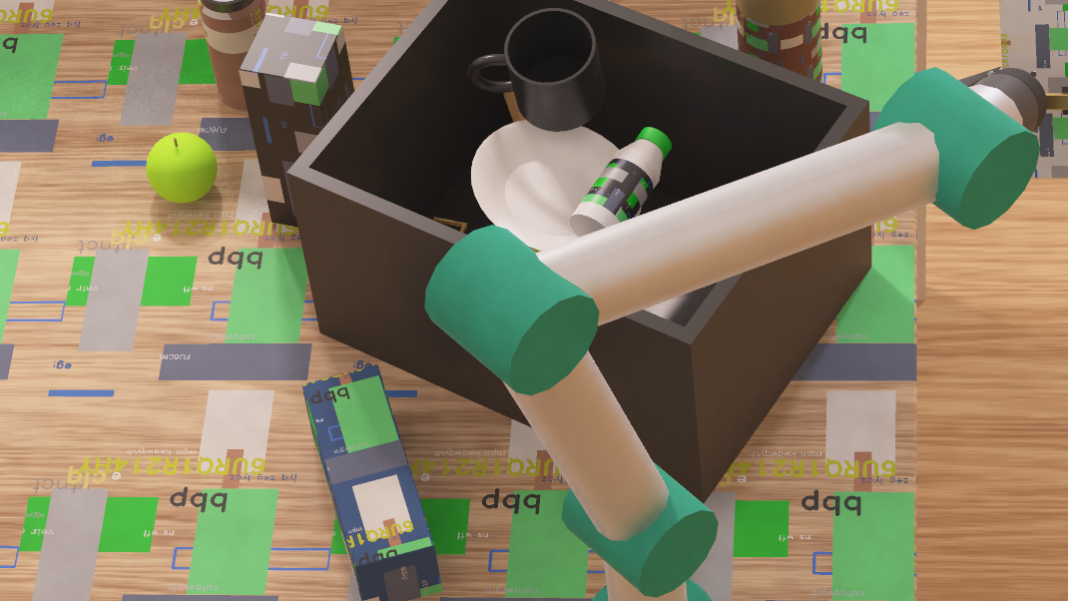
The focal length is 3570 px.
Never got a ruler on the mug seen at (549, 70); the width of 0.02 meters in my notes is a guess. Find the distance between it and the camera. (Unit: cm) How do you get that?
Real size ≈ 10.4 cm
Endpoints: (510, 31), (589, 119)
Size in the image = √((589 − 510)² + (119 − 31)²) = 118 px
Depth = focal length × real size ÷ size in the image = 3570 × 10.4 ÷ 118 = 314.6 cm
